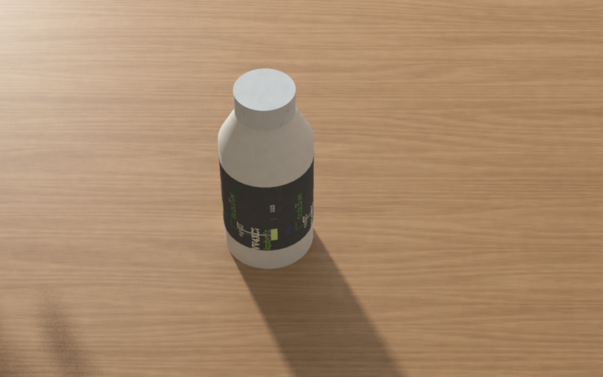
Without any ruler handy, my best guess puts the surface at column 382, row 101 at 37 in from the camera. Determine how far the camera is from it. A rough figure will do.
The depth at the surface at column 382, row 101 is 28 in.

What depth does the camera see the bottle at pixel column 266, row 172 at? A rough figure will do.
The bottle at pixel column 266, row 172 is at a depth of 23 in.

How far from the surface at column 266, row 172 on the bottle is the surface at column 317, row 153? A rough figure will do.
Taking depth into account, the surface at column 266, row 172 on the bottle and the surface at column 317, row 153 are 5 in apart.

